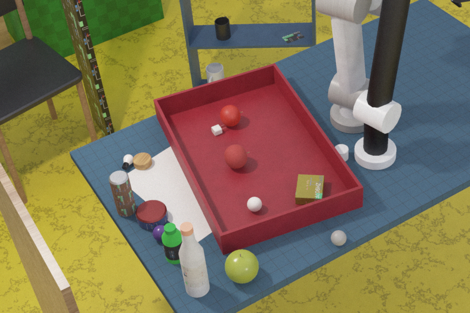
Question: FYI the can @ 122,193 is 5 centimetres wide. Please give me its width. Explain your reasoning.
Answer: Real span = 5.0 cm (your figure)
No estimate is needed, so the answer is 5.0 cm.
